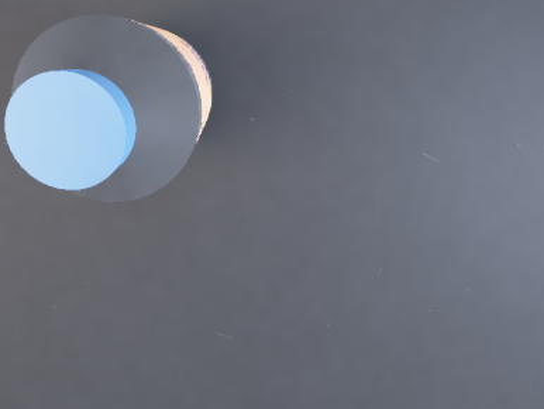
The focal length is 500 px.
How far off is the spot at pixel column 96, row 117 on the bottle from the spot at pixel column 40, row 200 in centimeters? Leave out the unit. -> 16.5
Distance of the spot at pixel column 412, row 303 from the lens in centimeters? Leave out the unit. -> 30
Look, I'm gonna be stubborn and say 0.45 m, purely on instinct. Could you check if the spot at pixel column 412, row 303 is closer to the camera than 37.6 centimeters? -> yes
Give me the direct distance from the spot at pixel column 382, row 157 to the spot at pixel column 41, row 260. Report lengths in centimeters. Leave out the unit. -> 19.7
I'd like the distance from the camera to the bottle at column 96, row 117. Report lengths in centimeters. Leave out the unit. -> 12.5
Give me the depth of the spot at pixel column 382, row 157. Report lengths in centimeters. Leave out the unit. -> 27.3
